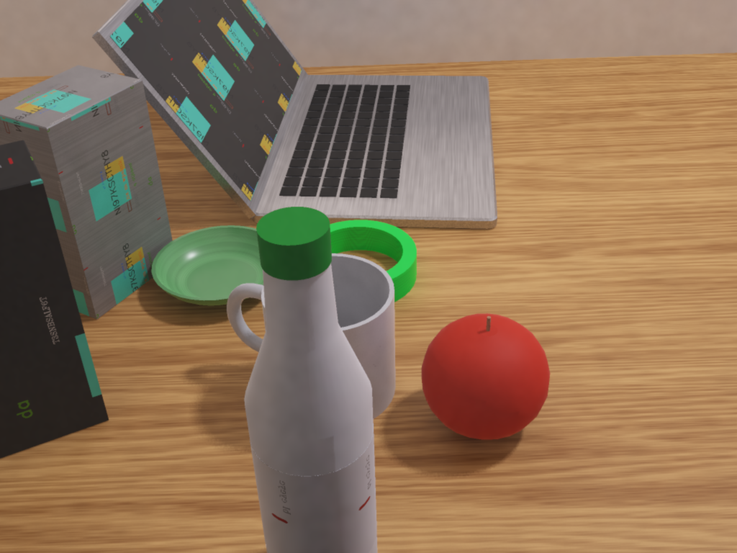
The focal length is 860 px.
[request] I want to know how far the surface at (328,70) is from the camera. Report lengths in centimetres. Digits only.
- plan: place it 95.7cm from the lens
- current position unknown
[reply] 109.3
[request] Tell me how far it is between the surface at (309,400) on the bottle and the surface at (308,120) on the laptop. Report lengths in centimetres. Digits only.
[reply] 61.2
